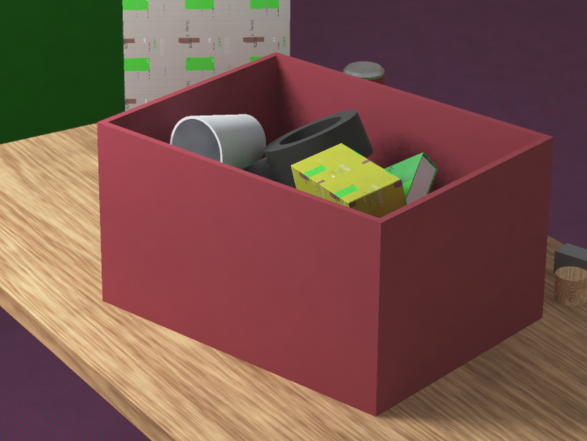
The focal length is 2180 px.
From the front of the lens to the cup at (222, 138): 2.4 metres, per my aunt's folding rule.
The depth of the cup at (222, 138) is 2.4 metres.
